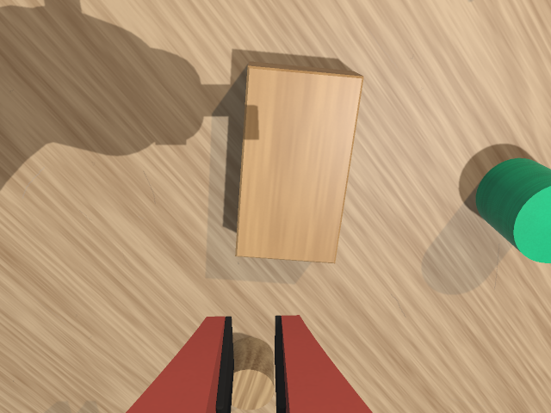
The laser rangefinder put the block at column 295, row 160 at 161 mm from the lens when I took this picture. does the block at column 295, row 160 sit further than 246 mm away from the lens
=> no
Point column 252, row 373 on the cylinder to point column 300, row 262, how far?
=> 51 mm
